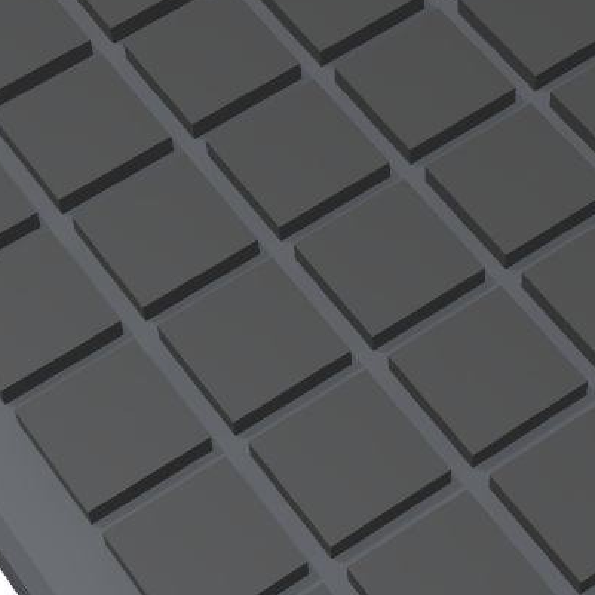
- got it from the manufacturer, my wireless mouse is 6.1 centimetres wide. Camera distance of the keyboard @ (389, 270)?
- 25.9 centimetres
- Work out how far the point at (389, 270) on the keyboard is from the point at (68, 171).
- 4.1 centimetres
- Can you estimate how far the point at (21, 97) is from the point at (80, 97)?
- 0.9 centimetres
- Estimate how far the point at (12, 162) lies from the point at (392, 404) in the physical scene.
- 5.9 centimetres
